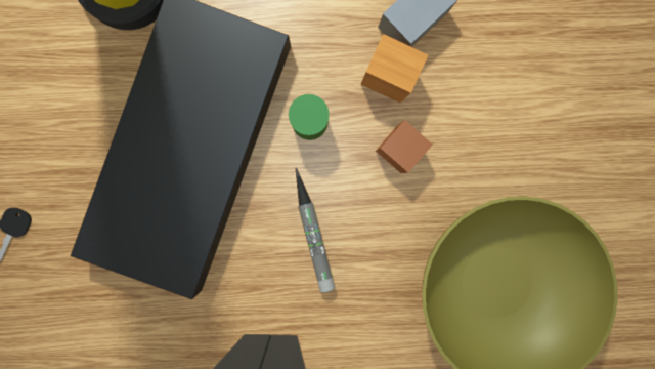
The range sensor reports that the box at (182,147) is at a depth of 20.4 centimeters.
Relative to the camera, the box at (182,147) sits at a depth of 20.4 centimeters.
